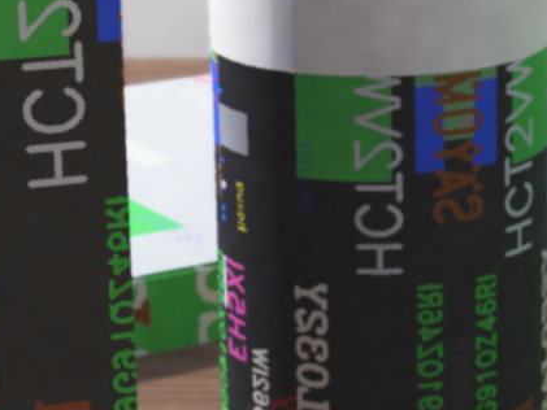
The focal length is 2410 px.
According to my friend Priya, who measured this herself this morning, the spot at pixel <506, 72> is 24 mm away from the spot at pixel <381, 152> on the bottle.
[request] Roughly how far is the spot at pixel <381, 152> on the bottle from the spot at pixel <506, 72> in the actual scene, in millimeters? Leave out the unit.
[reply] 24
